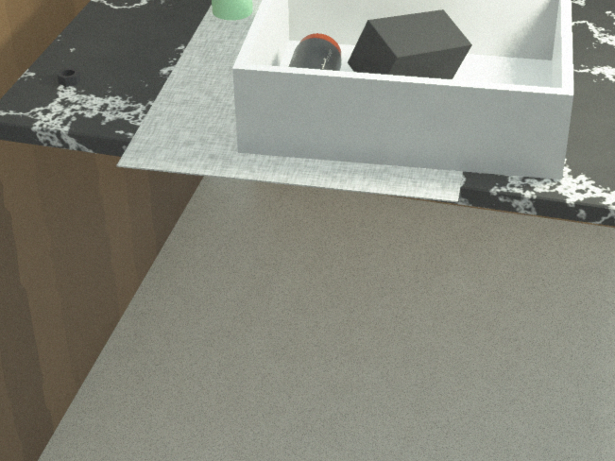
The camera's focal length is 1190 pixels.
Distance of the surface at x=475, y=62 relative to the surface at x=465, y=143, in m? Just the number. 0.3
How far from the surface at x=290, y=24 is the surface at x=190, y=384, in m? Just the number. 0.9
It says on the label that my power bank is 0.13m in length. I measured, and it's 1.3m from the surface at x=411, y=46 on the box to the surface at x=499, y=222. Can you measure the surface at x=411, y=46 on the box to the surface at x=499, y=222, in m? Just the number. 1.3
